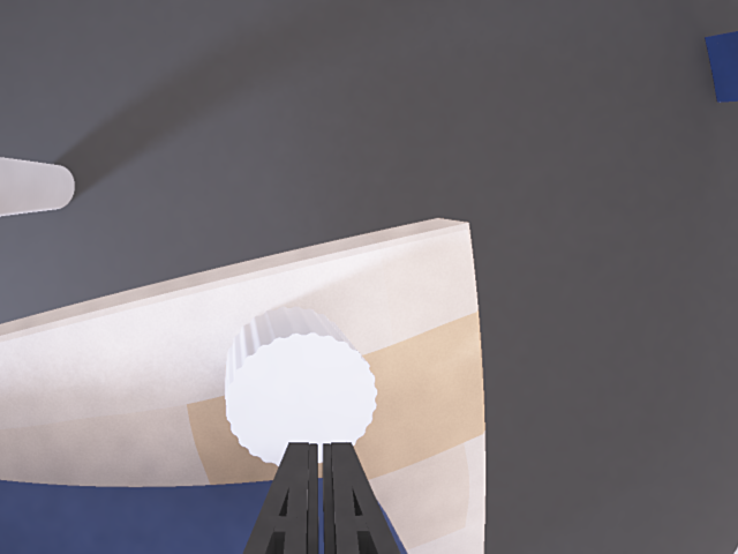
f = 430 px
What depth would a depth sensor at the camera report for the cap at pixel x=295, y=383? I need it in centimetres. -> Around 11.8 centimeters.
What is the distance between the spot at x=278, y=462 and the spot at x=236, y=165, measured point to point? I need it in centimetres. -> Around 76.4 centimeters.
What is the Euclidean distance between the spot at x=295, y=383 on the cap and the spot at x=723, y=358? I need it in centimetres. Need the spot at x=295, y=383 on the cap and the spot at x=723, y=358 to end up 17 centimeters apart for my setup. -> Around 233.7 centimeters.
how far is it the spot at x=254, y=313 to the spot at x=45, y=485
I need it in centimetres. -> Around 11.7 centimeters.
